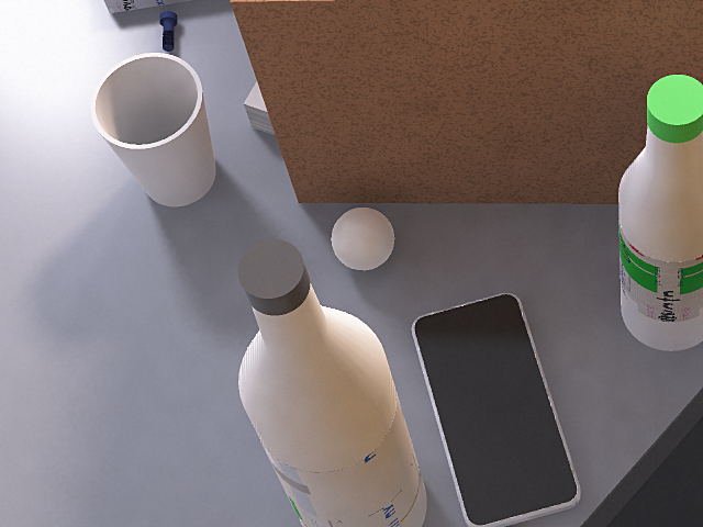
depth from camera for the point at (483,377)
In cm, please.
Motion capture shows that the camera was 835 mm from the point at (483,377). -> 83.5 cm
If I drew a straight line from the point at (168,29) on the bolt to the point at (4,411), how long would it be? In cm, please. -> Roughly 23 cm
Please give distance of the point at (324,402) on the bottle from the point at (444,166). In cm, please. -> Roughly 22.3 cm
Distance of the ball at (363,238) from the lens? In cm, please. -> Roughly 85.4 cm
